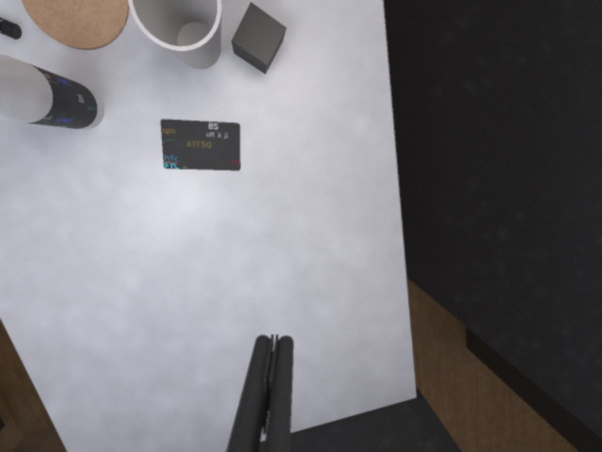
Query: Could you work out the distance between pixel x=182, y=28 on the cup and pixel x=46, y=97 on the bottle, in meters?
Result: About 0.15 metres
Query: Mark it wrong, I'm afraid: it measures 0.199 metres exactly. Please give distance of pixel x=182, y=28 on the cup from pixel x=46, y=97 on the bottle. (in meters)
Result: 0.199 metres
